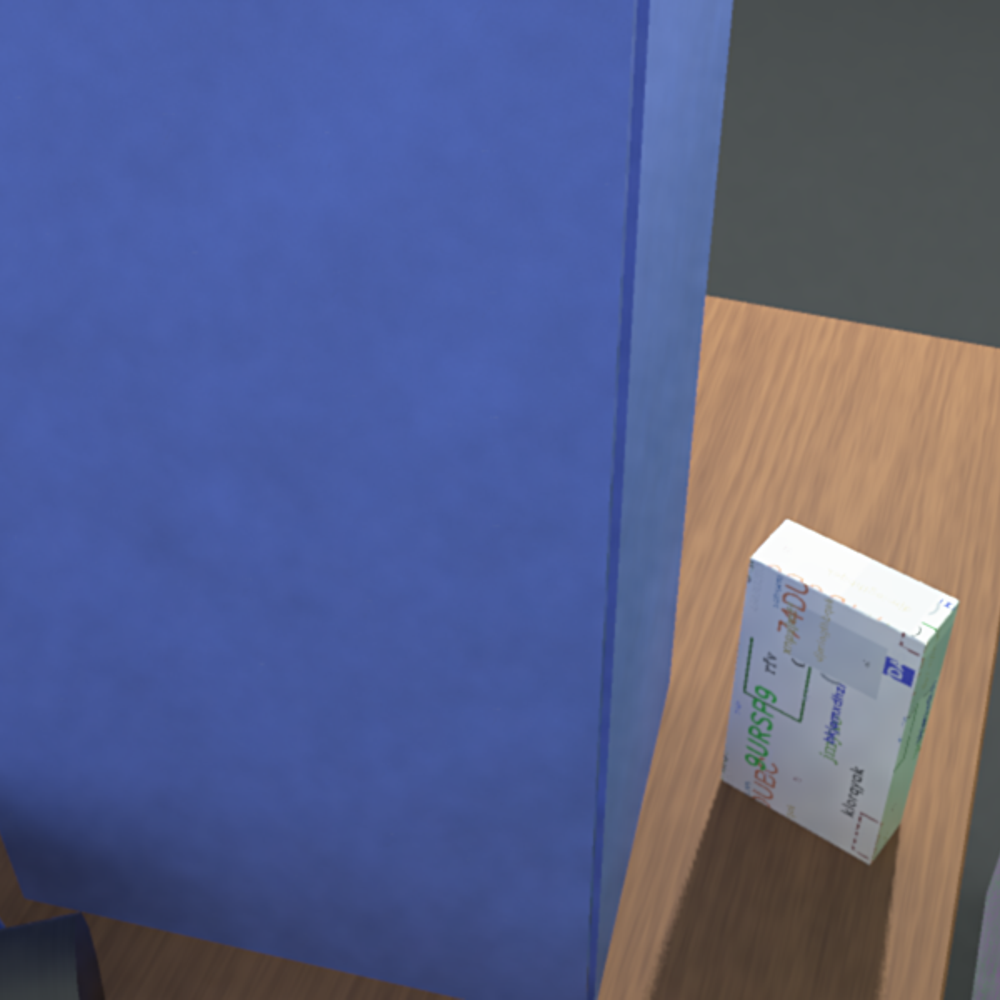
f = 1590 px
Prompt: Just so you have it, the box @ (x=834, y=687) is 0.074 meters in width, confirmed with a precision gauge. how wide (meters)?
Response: 0.074 meters

